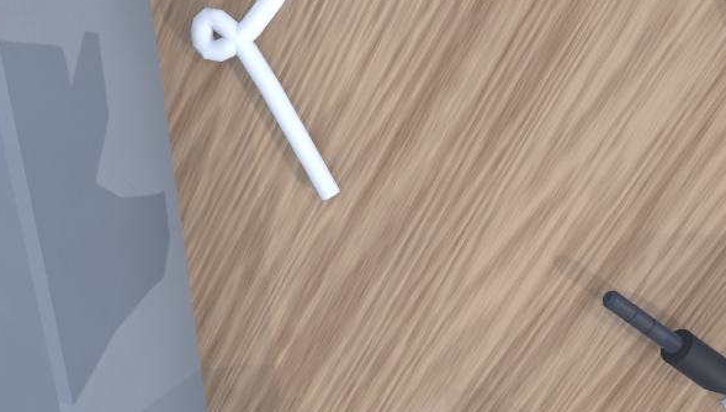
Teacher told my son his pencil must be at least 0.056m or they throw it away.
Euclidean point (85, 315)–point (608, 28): 0.161m
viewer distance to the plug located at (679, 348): 0.177m
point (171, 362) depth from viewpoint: 0.179m
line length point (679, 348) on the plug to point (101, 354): 0.172m
